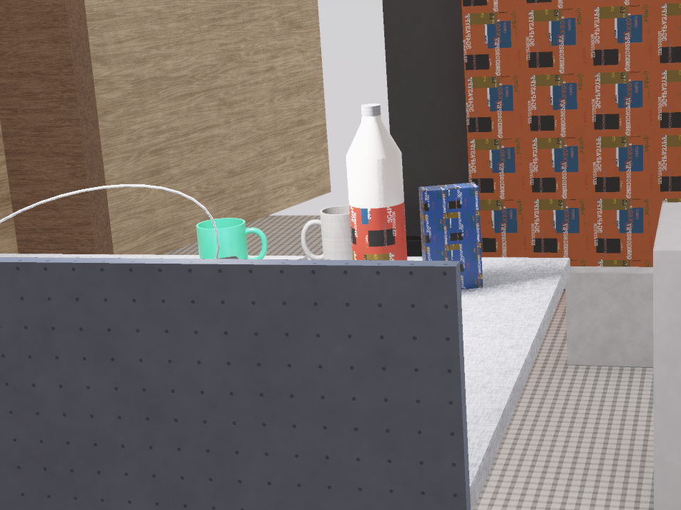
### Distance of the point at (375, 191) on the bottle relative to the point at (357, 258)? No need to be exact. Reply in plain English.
They're about 0.1 meters apart.

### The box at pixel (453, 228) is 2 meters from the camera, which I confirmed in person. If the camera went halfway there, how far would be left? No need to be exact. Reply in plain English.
Going by the figure you gave, it's 1 meter.

